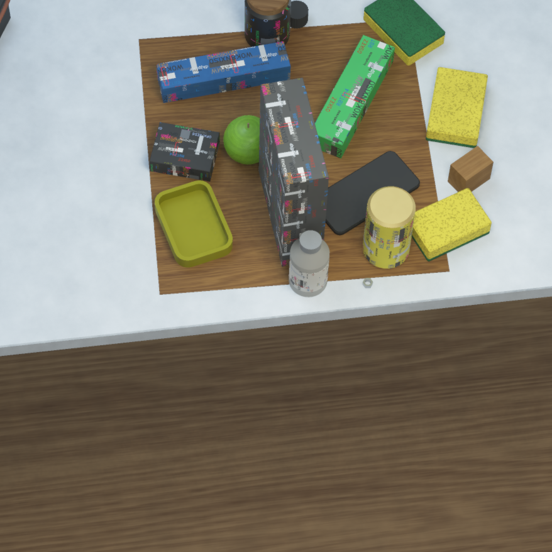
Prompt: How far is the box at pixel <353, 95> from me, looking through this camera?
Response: 2.94 m

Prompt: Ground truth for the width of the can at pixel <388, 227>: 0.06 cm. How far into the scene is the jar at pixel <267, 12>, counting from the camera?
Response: 2.93 m

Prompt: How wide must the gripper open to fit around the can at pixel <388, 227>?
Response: 0.06 cm can't be right. It looks like about 0.06 m.

